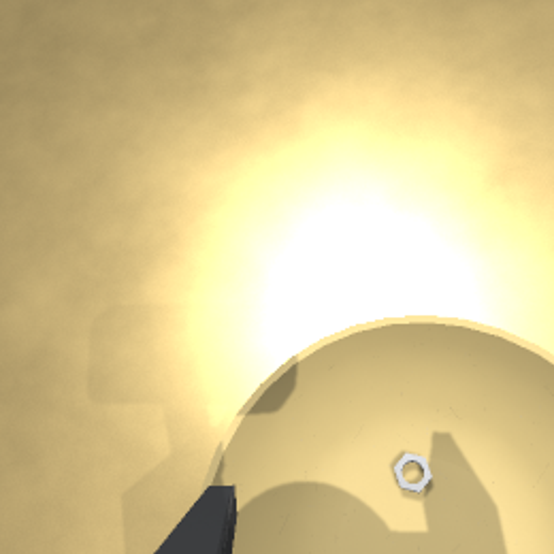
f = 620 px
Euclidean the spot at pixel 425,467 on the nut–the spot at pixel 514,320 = 76 millimeters
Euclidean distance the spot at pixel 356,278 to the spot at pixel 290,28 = 166 millimeters
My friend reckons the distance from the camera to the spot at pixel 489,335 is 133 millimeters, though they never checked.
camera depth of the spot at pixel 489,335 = 224 millimeters
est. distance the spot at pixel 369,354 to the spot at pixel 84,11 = 302 millimeters
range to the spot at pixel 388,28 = 343 millimeters
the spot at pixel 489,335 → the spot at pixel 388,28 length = 204 millimeters
